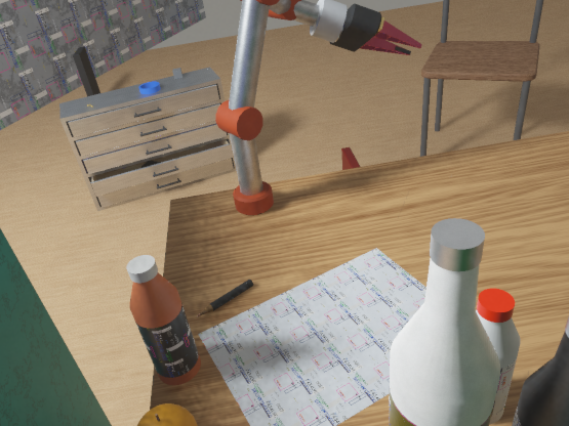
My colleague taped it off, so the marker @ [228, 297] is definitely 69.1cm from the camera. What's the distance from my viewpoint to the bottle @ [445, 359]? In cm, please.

32.3

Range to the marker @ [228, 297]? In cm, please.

69.1

